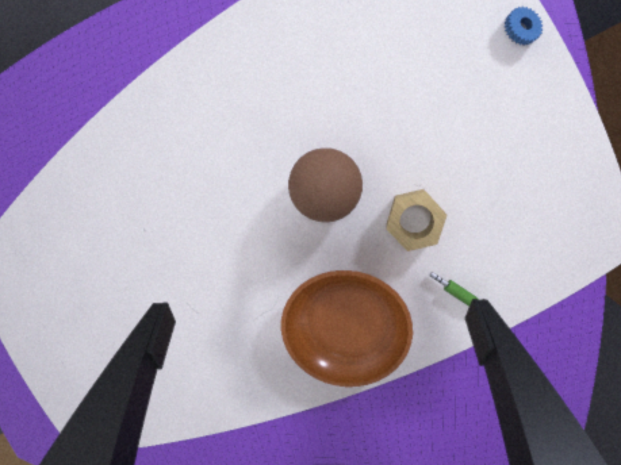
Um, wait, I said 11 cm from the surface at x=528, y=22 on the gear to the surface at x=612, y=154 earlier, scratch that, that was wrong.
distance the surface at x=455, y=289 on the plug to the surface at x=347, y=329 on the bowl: 7.7 cm
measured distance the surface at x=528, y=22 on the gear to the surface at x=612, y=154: 10.4 cm
